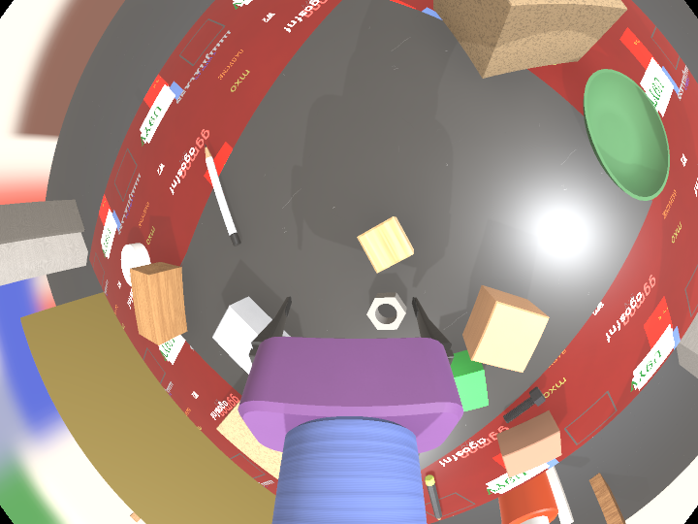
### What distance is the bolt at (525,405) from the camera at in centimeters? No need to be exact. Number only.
18

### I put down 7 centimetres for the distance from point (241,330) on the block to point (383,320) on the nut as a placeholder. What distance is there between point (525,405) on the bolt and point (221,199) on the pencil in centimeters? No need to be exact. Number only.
34

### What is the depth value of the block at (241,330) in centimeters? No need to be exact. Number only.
21

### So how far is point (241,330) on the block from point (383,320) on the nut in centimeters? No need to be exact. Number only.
12

